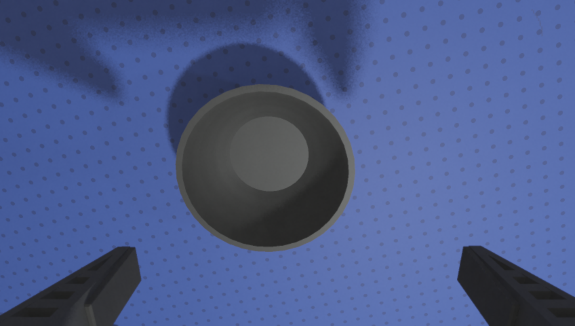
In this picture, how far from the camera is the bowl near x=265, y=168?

The camera depth at the bowl near x=265, y=168 is 7.5 inches.

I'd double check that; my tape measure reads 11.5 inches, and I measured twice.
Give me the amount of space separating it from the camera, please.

The camera sees the bowl near x=265, y=168 at a depth of 11.5 inches.

